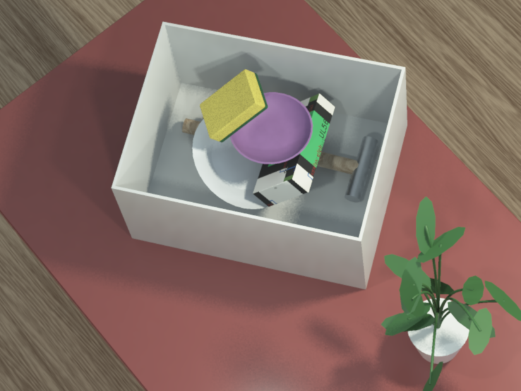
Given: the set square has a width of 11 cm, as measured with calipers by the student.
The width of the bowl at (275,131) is 12 cm.
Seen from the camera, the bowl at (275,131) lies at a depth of 300 cm.
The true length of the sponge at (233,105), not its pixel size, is 11 cm.
